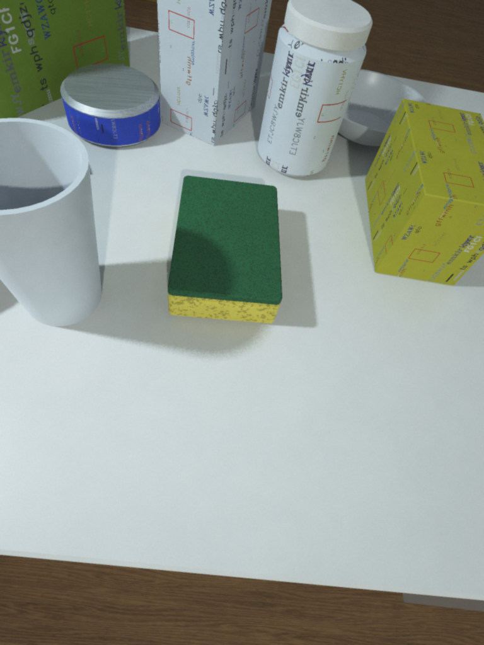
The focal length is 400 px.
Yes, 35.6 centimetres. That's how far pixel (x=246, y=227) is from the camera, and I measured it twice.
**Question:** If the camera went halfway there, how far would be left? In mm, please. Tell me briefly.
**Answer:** It works out to 178 millimeters.

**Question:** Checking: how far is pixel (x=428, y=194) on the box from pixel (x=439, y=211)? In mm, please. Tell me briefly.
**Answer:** 21 millimeters

